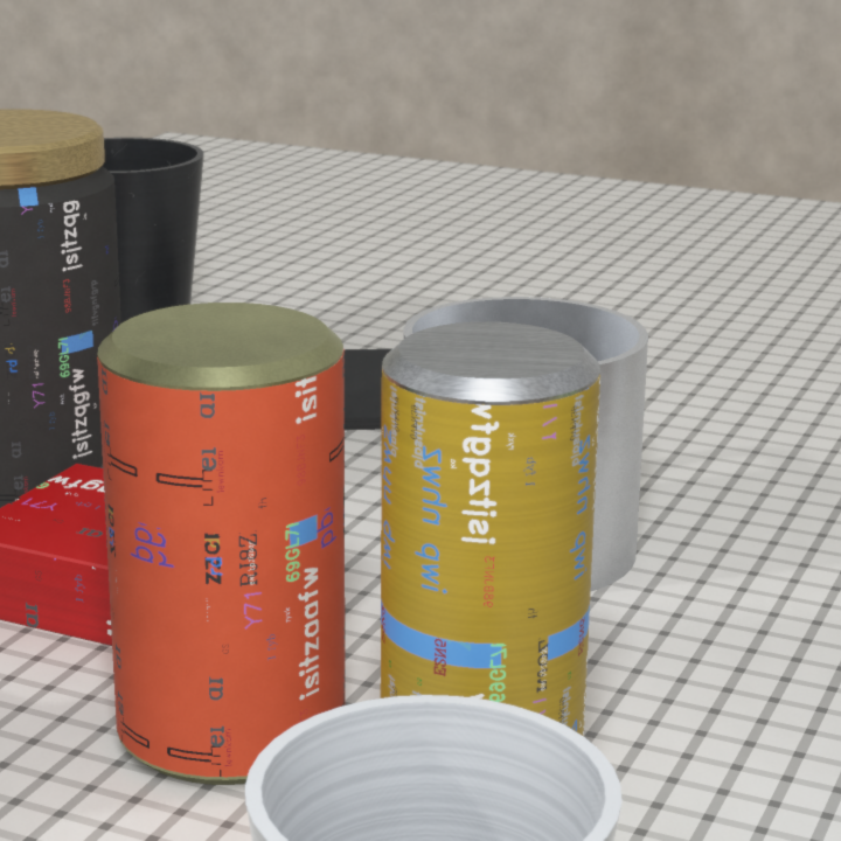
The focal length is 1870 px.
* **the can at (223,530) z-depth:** 48.8 centimeters
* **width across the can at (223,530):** 6.4 centimeters
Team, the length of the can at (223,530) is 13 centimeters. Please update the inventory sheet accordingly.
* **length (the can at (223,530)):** 13 centimeters
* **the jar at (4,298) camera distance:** 64.4 centimeters
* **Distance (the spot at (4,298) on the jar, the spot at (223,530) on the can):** 20.3 centimeters
